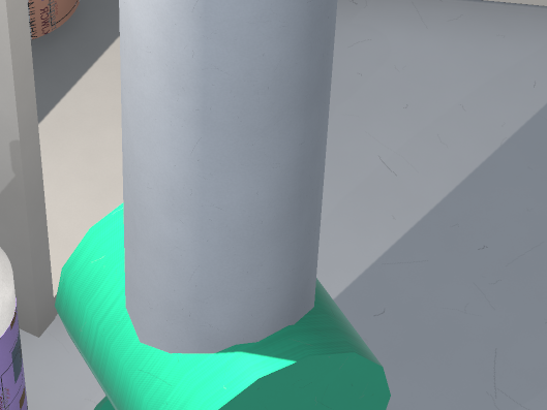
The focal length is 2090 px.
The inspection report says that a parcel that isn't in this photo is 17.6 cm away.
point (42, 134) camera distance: 103.9 cm
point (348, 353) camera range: 77.6 cm
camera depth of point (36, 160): 89.4 cm
